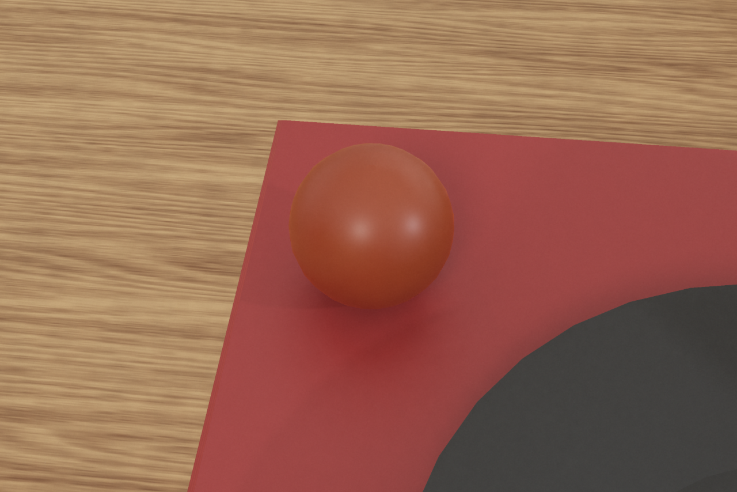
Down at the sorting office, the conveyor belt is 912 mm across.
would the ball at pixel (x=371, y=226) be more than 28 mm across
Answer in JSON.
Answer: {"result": true}
